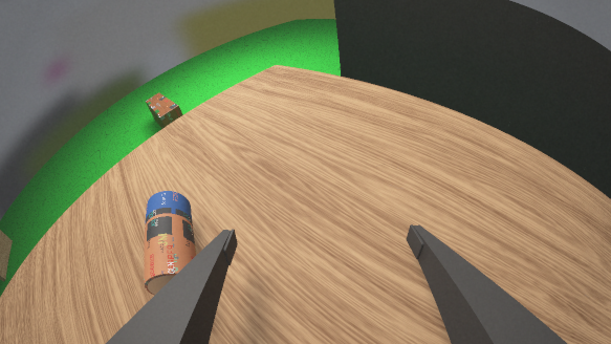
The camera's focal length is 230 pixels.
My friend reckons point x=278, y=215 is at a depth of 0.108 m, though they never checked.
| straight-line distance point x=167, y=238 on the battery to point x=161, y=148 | 0.168 m |
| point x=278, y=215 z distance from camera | 0.143 m |
